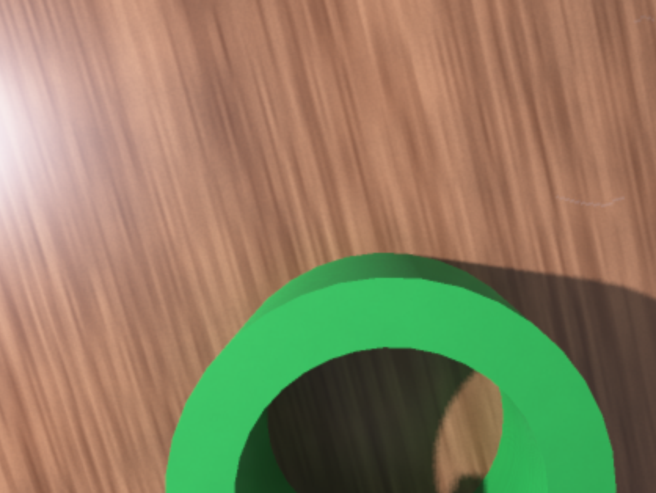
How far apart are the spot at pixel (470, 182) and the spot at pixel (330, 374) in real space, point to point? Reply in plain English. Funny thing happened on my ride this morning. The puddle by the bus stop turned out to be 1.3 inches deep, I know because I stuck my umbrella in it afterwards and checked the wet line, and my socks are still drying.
It comes to 2.9 inches.
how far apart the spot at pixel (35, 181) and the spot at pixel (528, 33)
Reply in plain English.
My estimate is 6.1 inches.
